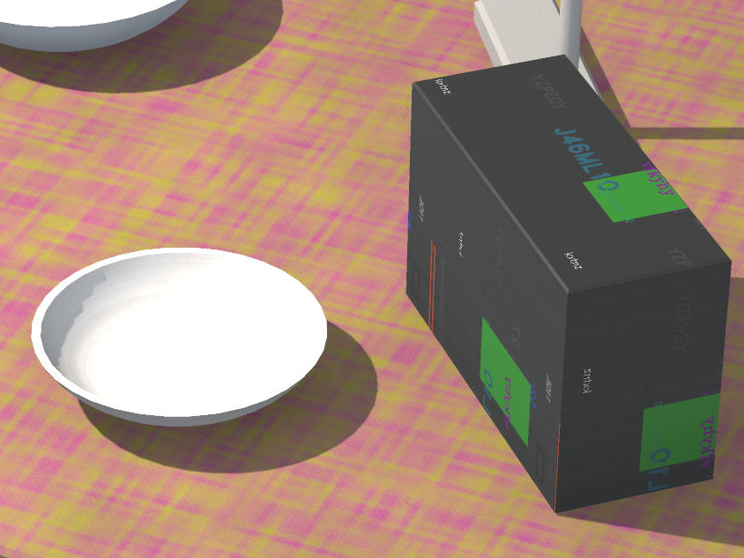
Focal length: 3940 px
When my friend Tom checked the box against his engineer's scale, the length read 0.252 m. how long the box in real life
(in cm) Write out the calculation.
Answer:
Physical span = 25.2 cm, as given
There's nothing to calculate: the length is 25.2 cm.
